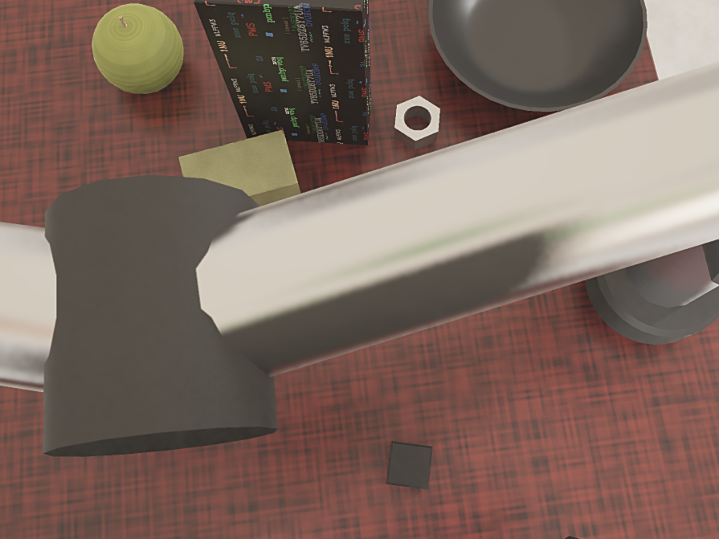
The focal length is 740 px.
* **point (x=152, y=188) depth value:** 8.7 in.
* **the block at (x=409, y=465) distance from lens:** 18.3 in.
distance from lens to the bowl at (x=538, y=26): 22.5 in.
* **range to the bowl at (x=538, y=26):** 22.5 in.
